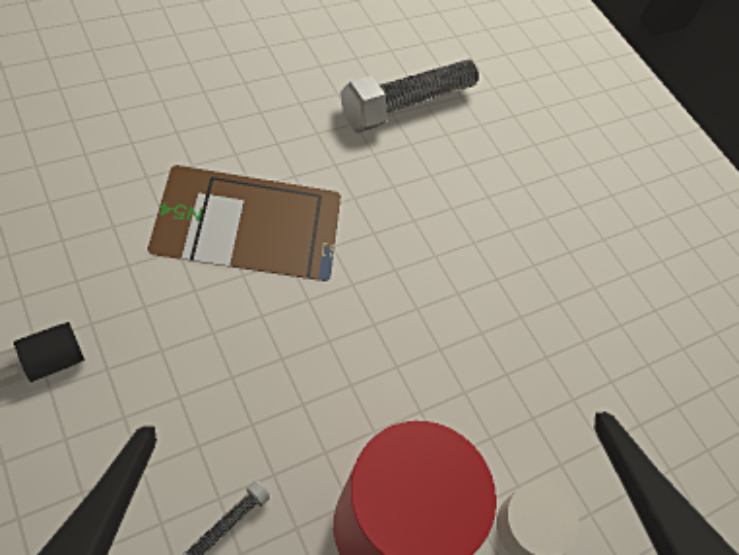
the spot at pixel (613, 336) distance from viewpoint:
36 centimetres
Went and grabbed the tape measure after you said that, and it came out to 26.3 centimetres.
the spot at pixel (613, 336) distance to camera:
26.3 centimetres
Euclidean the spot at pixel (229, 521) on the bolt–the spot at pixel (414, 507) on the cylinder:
5.6 centimetres
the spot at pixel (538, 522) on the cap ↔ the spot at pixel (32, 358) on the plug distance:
15.4 centimetres
